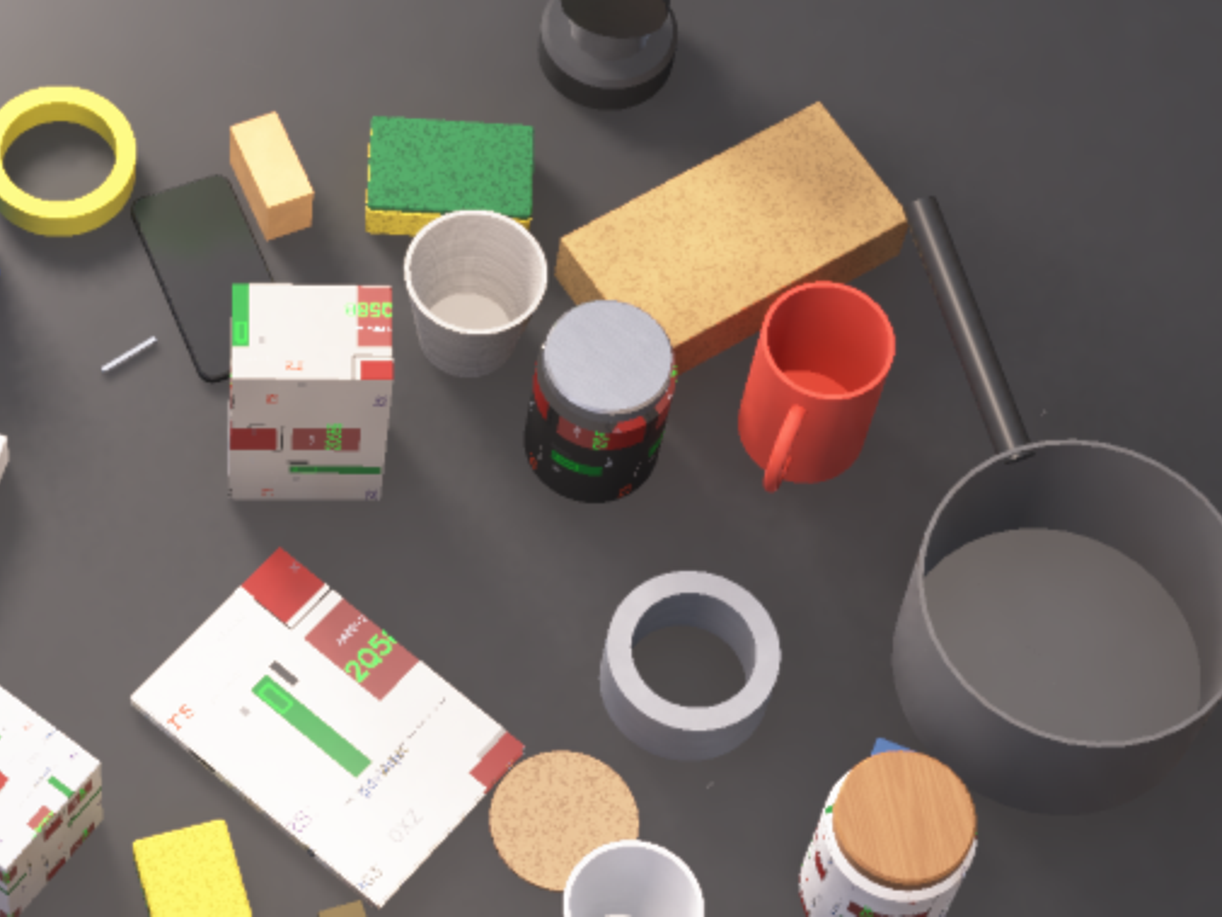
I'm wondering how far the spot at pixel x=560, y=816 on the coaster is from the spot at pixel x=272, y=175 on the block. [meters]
0.46
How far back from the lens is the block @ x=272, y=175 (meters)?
2.52
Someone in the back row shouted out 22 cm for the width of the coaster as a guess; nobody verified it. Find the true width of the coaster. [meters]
0.09
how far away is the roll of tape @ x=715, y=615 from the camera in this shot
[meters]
2.41
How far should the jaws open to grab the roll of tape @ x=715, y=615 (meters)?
0.1
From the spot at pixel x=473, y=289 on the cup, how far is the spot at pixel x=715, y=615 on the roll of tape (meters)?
0.28
